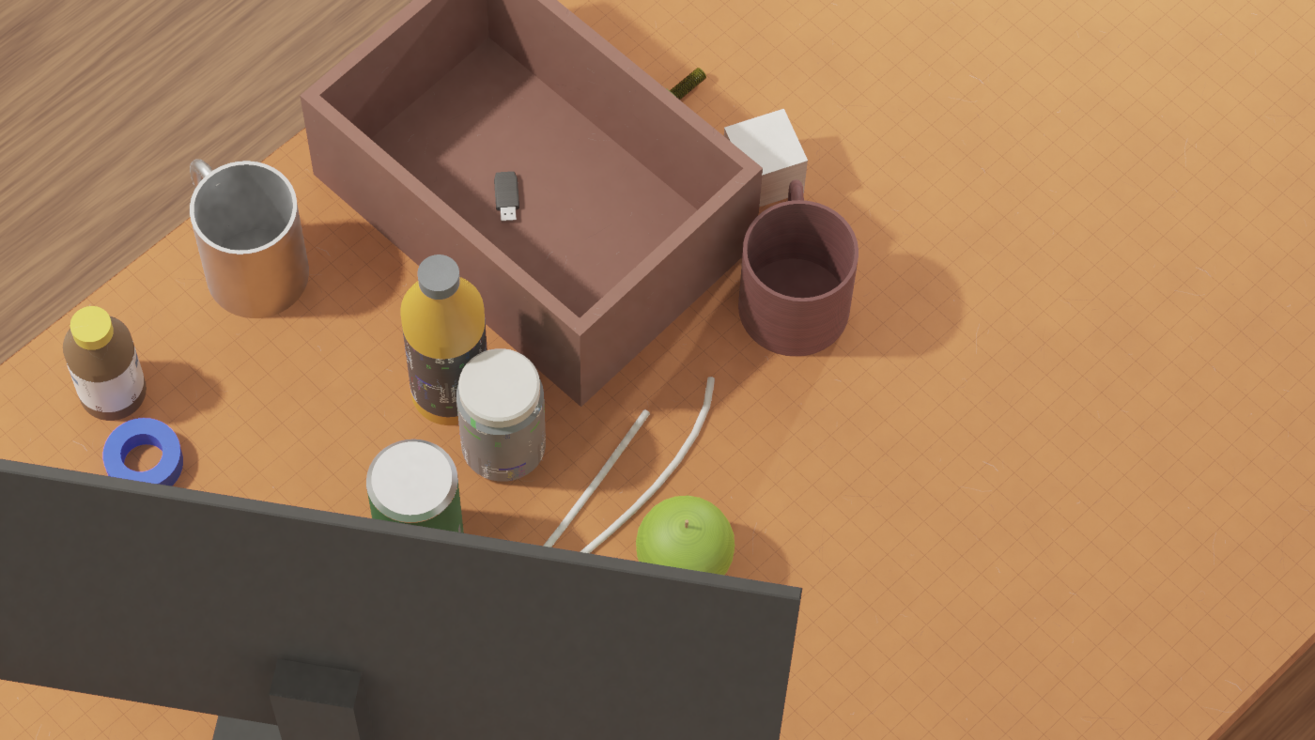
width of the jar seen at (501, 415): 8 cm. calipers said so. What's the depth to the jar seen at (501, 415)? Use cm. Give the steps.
Actual size ≈ 8.0 cm (your figure)
Opposite edges: (458, 417), (544, 412)
Apparent size = √((544 − 458)² + (417 − 412)²) = 86 px
Focal length ≈ 2990 px
Distance from the camera = focal length × actual size ÷ apparent size = 2990 × 8.0 ÷ 86 = 278.1 cm
